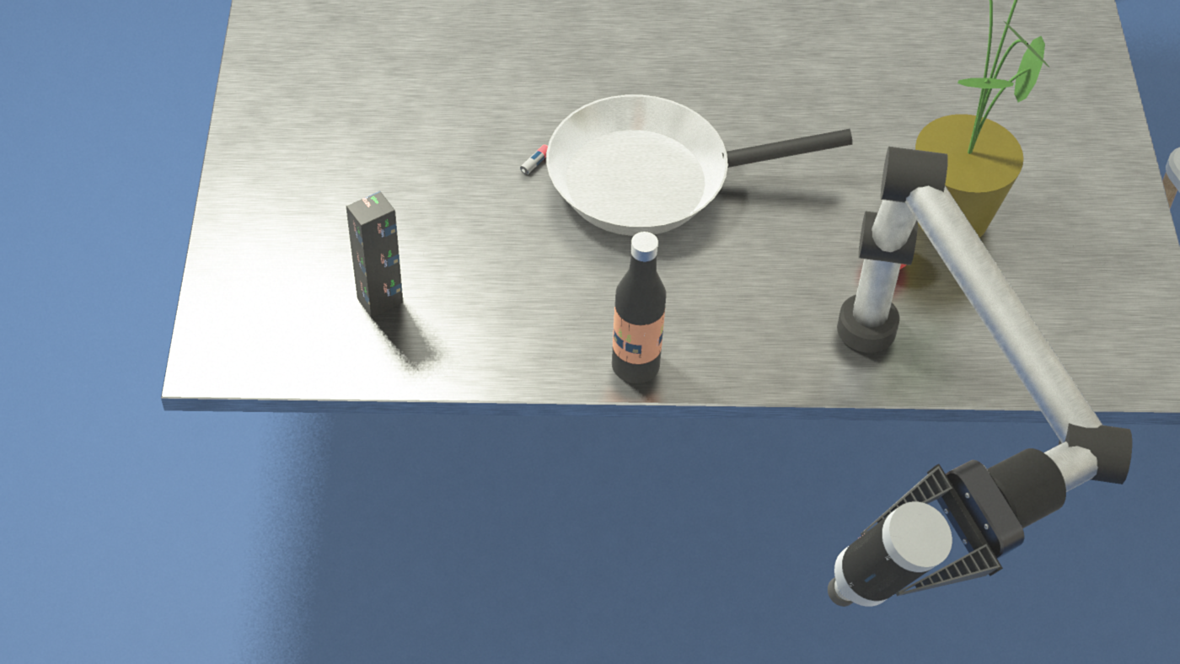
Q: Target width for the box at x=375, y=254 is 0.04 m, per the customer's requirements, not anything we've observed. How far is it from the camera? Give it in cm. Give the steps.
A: Physical span ≈ 5.5 cm
Edge pixels: (352, 257), (397, 251)
Apparent span = √((397 - 352)² + (257 - 251)²) = 45 px
Focal length ≈ 1830 px
Depth = focal length · physical span / apparent span = 1830 · 5.5 / 45 = 223.7 cm
